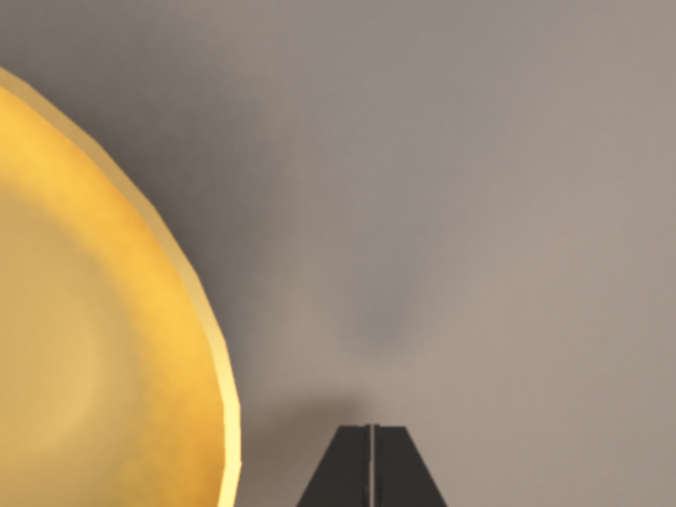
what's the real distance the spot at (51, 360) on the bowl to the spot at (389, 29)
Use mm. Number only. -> 124
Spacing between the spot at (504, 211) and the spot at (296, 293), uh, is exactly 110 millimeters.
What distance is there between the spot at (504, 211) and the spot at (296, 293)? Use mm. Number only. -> 110
